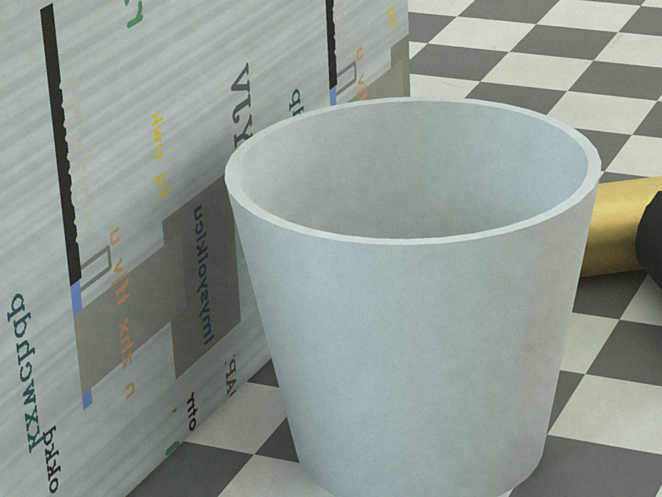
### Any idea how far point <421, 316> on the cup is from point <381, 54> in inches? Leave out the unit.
6.2

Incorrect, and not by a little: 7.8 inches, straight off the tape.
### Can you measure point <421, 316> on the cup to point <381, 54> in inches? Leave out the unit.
7.8

